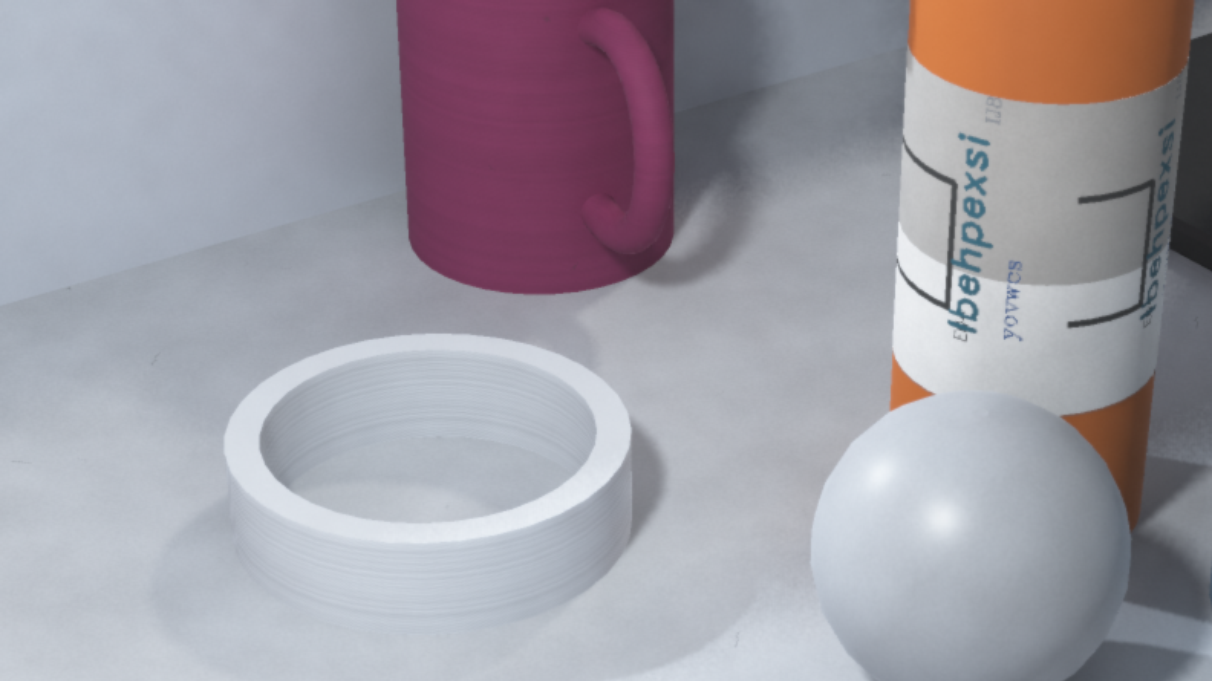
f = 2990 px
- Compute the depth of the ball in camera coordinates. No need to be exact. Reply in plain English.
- The depth is 59 cm.
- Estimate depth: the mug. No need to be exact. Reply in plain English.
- I'd estimate 76 cm.
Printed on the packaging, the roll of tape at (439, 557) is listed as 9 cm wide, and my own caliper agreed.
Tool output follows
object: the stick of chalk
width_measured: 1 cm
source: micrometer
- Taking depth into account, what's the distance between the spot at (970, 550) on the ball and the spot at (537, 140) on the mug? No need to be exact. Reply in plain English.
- It comes to 22 cm.
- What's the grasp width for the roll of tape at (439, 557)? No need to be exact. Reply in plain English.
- The answer is 9 cm.
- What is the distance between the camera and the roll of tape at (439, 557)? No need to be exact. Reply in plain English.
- 65 cm from the camera.
